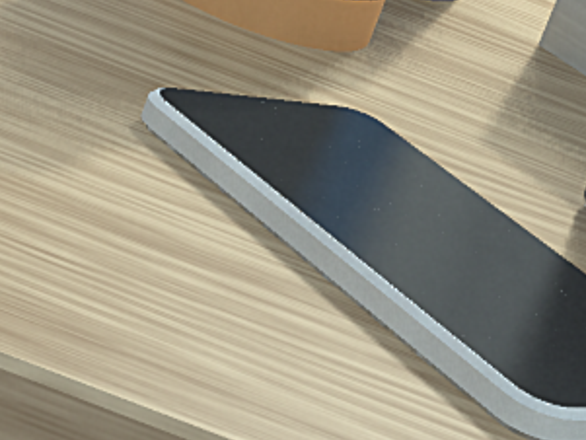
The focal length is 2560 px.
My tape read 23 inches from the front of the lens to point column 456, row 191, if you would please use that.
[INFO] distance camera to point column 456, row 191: 23 inches
